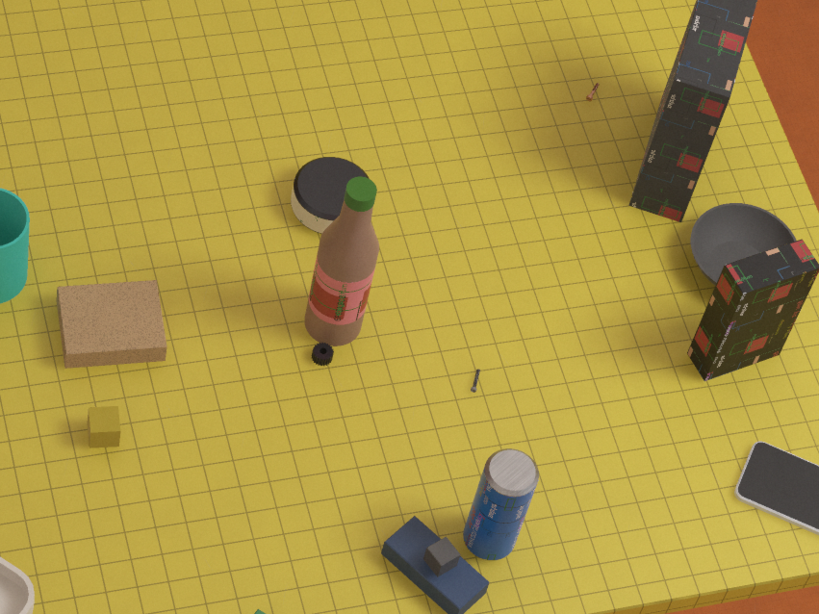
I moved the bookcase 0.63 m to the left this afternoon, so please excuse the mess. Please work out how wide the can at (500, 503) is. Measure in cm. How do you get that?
Depth ≈ 242.8 cm
Edges: (474, 496), (525, 513)
Size in pixels = √((525 − 474)² + (513 − 496)²) = 54 px
Focal length ≈ 2530 px
Actual size = depth × size in pixels ÷ focal length = 242.8 × 54 ÷ 2530 = 5.2 cm
